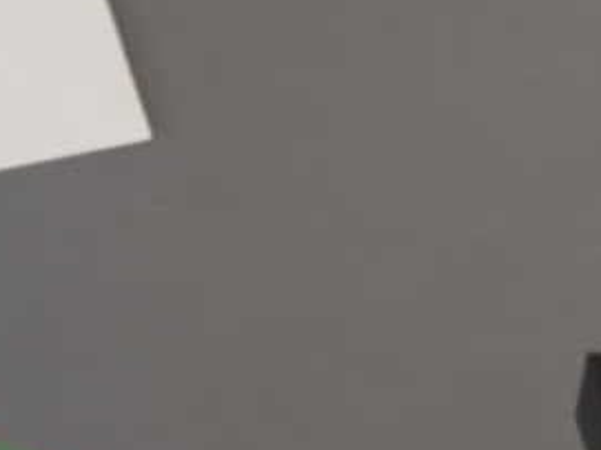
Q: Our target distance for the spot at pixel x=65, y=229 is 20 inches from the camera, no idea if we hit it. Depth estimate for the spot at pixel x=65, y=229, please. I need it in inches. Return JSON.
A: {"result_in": 17.8}
